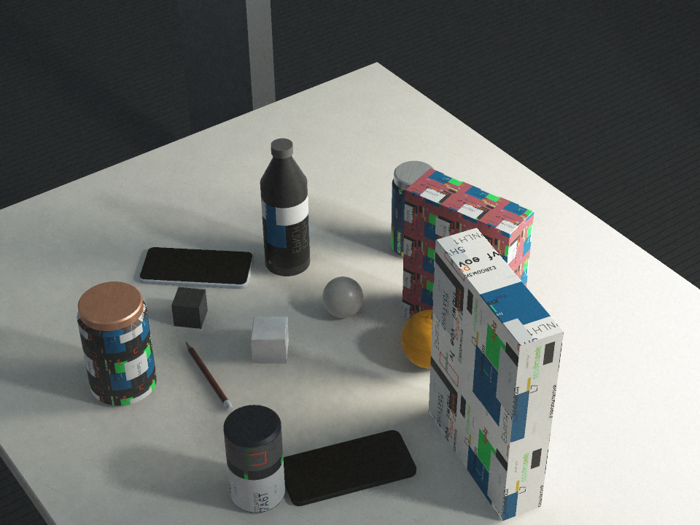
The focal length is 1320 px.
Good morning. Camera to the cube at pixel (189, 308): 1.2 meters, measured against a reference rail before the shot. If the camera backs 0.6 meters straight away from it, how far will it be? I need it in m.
That comes to 1.8 meters.
